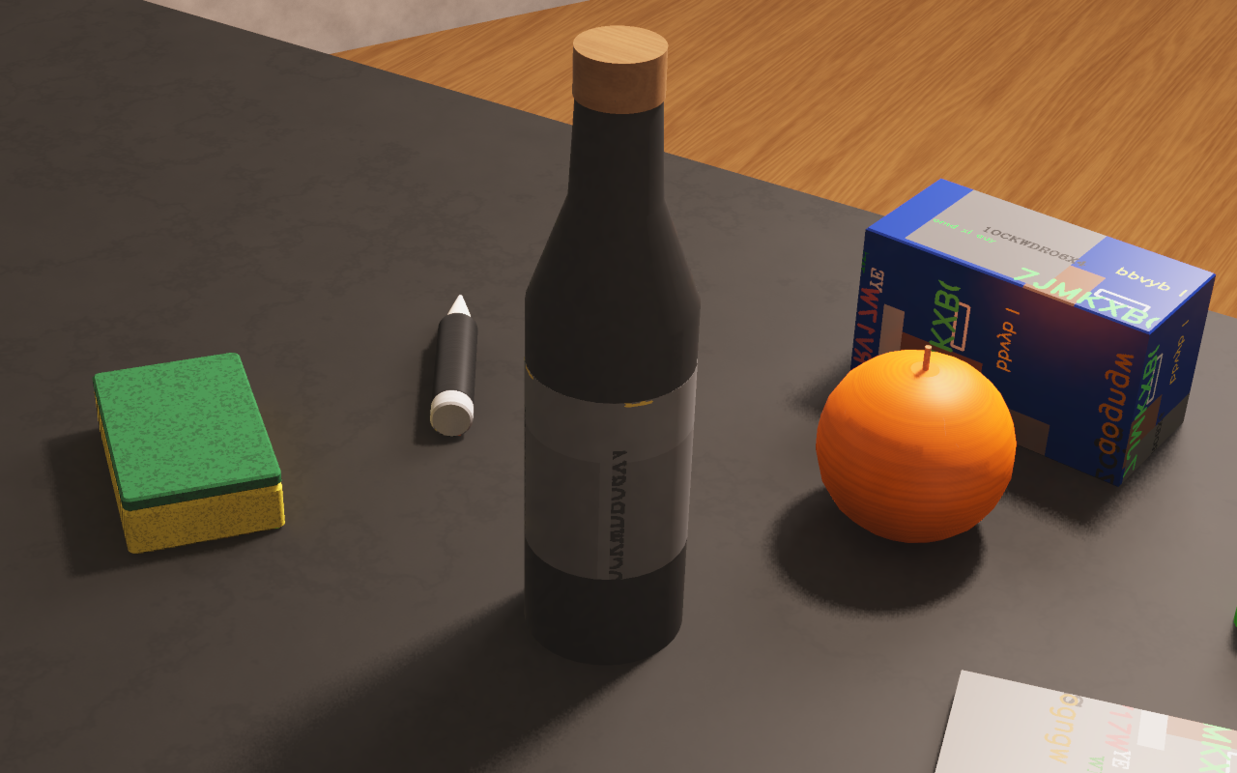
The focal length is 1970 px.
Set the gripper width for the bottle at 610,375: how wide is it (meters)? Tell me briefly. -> Around 0.059 meters across.
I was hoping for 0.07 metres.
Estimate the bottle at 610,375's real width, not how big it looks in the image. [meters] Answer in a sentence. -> It measures about 0.059 meters.
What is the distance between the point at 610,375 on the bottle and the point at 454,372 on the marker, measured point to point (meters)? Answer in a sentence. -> That's roughly 0.21 meters.
